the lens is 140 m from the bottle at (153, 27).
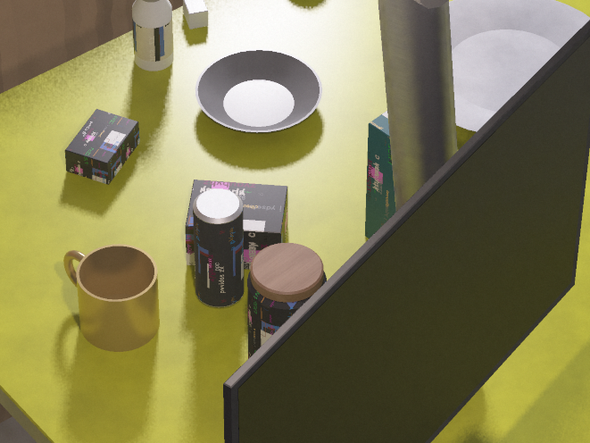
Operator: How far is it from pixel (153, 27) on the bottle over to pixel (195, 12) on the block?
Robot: 0.1 m.
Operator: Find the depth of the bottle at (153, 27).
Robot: I think there's been a mix-up: it looks like 3.09 m, not 140 m.
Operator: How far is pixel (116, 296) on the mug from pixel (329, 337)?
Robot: 0.67 m.
